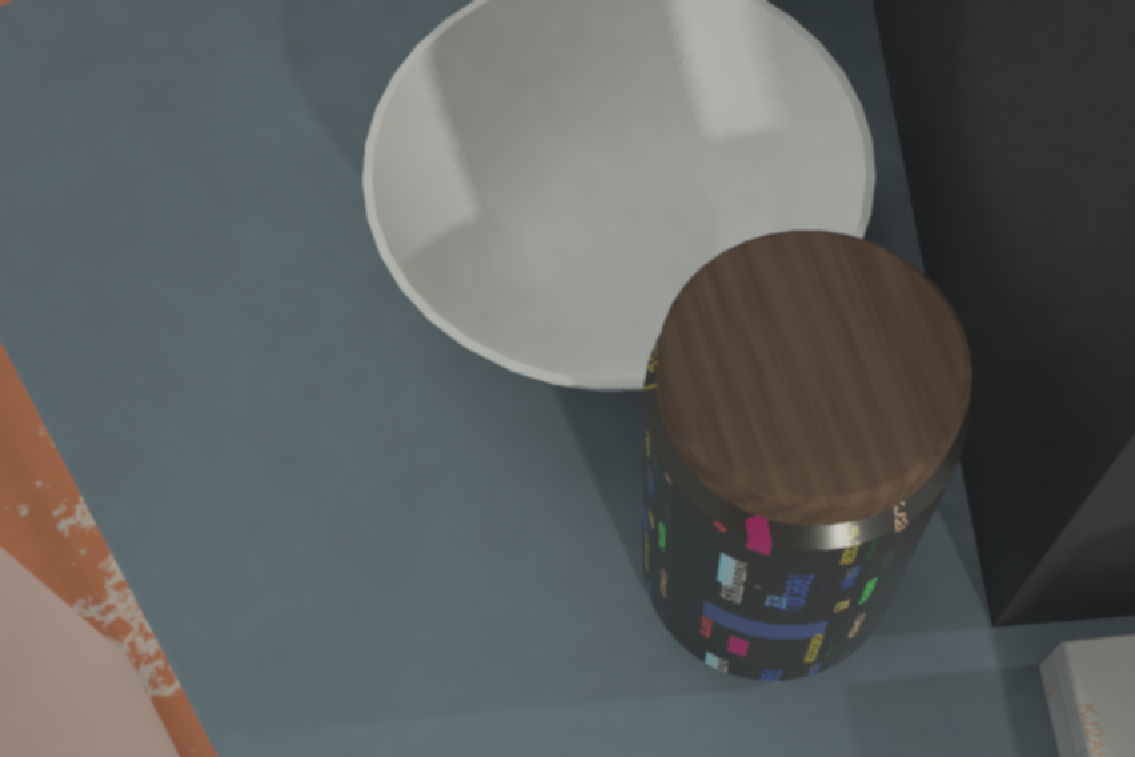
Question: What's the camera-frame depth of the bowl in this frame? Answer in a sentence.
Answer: The depth is 52.3 cm.

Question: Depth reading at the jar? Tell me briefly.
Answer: Around 32.8 cm.

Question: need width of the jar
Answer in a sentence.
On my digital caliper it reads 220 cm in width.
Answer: 220 cm can't be right. It looks like about 7.7 cm.

